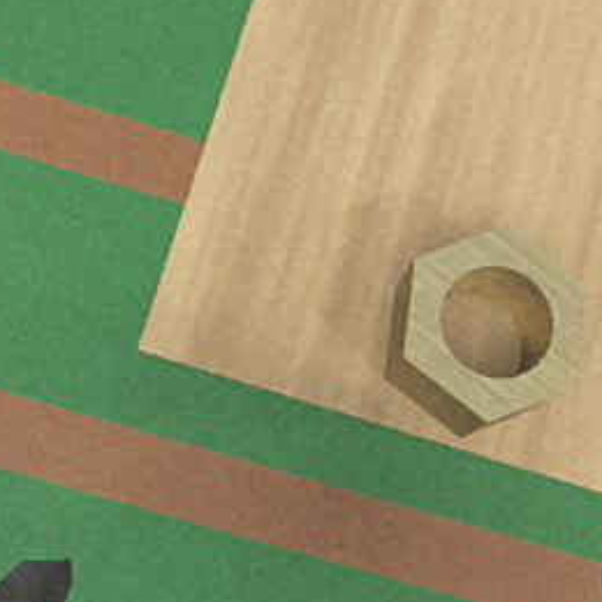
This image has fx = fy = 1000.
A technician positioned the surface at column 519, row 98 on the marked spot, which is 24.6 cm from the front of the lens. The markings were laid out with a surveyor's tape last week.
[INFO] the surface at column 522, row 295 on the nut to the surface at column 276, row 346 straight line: 5.4 cm
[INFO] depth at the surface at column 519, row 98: 24.6 cm
